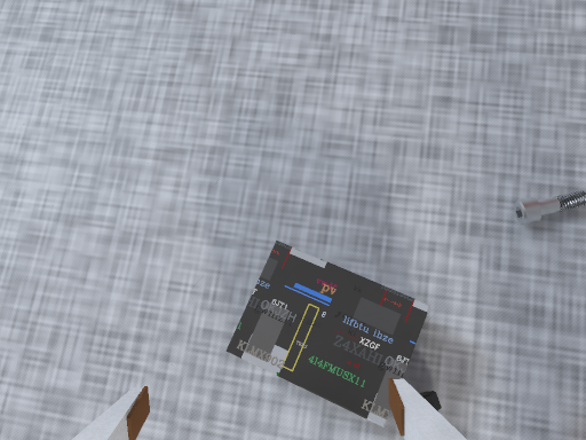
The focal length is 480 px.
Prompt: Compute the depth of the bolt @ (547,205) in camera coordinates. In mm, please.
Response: About 292 mm

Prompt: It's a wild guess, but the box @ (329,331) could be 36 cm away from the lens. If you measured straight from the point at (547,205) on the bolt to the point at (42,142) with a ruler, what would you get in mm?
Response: About 350 mm

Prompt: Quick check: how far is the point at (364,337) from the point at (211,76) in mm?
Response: About 219 mm

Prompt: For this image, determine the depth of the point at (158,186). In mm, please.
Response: About 337 mm

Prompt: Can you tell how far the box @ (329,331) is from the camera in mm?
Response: About 255 mm

